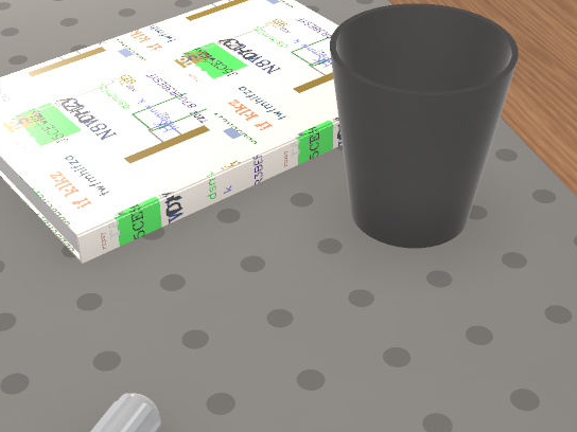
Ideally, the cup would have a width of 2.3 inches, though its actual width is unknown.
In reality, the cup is 3 inches wide.
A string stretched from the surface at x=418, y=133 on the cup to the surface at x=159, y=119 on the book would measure 6.9 inches.
